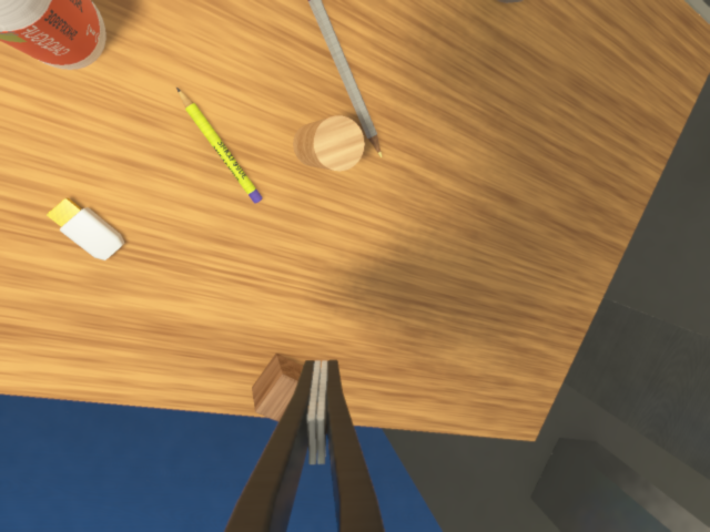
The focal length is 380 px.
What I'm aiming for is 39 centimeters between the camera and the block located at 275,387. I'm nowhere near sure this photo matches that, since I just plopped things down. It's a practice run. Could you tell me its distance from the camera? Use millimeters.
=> 319 mm
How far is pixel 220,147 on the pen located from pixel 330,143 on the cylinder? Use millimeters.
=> 93 mm
